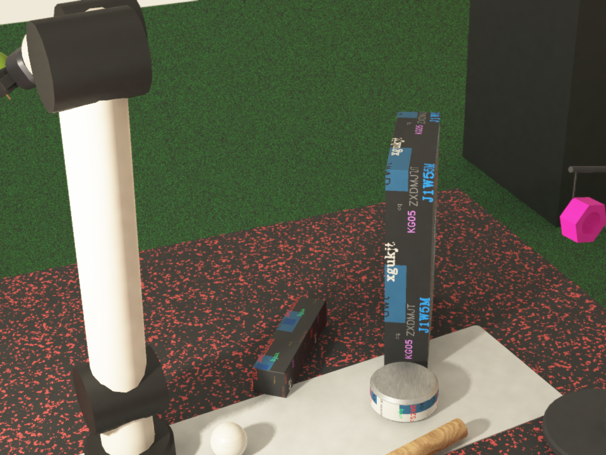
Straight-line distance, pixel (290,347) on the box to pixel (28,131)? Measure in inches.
Approximately 107.6 inches.

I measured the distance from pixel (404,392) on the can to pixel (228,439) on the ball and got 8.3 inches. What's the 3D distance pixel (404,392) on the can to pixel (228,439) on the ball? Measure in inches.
Straight line: 8.3 inches.

